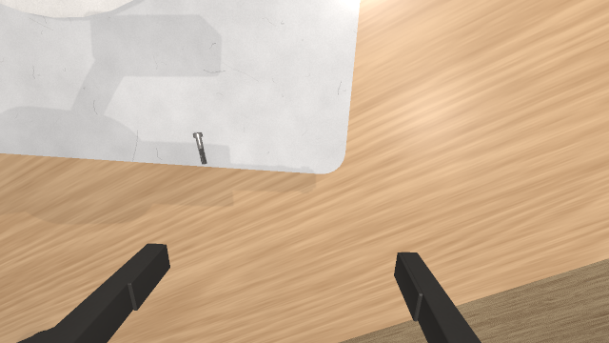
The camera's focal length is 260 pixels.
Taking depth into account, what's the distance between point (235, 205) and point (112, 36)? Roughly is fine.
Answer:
0.14 m
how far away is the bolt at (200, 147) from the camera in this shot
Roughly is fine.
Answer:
0.18 m
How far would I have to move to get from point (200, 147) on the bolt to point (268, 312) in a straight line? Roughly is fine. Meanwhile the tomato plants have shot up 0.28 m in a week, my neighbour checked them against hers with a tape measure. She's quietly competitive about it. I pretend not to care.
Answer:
0.15 m
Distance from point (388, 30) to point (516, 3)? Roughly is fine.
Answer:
0.07 m
